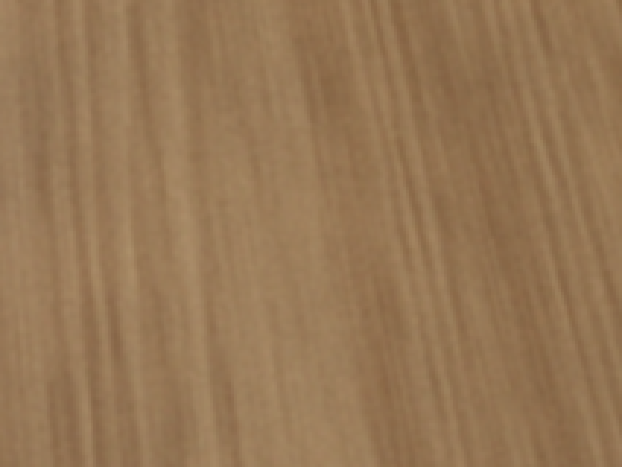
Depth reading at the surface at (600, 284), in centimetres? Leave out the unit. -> 32.9
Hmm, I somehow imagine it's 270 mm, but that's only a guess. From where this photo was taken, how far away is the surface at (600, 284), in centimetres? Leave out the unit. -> 32.9
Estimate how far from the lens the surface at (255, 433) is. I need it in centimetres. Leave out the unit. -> 28.4
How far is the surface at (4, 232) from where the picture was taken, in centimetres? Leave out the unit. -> 28.6
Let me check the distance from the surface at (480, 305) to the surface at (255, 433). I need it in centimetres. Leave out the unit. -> 8.4
